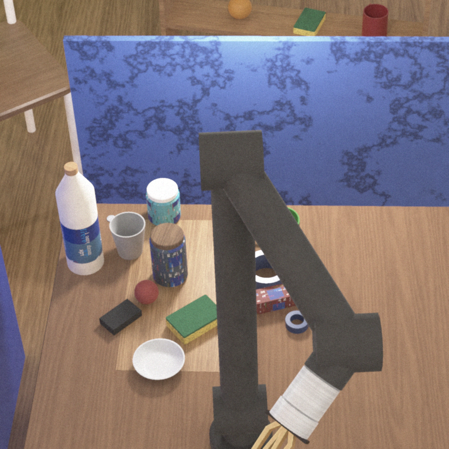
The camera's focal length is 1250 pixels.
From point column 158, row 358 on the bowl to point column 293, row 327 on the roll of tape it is 1 ft.
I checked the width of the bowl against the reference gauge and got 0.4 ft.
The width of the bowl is 0.4 ft.
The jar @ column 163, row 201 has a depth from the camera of 10.5 ft.
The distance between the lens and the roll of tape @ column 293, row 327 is 9.8 ft.
